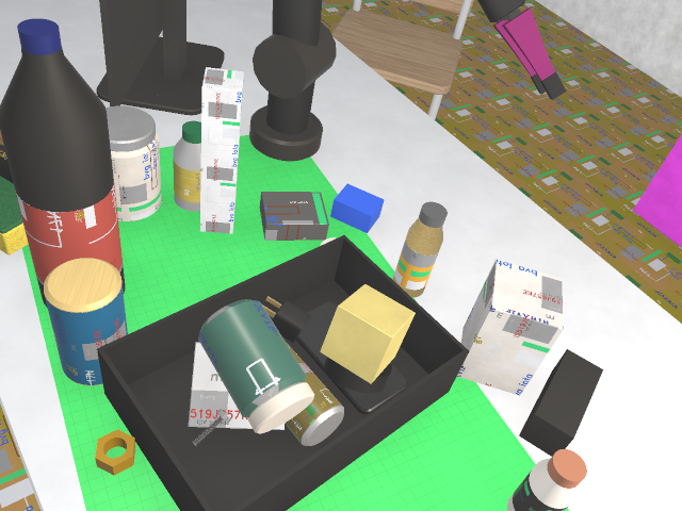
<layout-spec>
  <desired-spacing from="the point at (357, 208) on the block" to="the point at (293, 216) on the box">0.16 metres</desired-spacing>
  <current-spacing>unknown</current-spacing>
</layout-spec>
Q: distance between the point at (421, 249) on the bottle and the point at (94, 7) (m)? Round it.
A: 0.85
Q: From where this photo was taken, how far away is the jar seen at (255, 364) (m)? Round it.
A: 0.54
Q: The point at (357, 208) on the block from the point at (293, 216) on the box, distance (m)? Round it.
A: 0.09
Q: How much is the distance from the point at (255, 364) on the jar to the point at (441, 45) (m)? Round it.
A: 1.93
